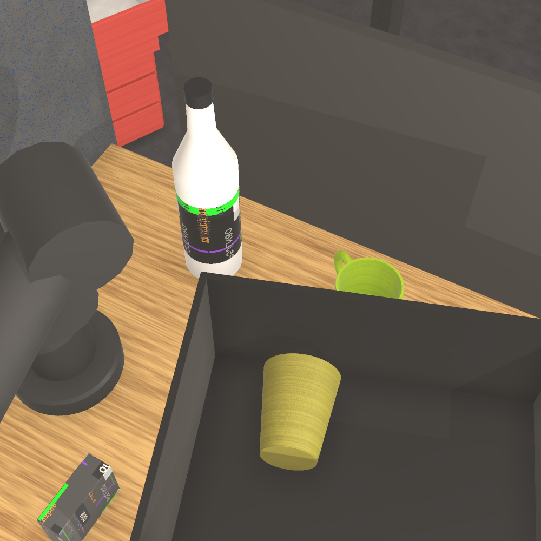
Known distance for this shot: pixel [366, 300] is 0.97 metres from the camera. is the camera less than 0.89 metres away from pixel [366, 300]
No
